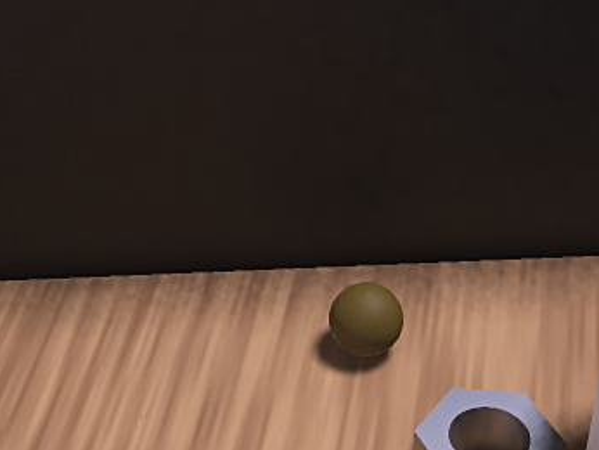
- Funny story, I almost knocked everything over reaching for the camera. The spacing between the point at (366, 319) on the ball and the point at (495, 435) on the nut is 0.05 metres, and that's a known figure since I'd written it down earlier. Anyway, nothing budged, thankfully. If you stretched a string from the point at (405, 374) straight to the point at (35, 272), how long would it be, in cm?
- approx. 12.3 centimetres
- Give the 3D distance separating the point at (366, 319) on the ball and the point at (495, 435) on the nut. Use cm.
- 5 centimetres
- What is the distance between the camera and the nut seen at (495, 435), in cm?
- approx. 38.9 centimetres
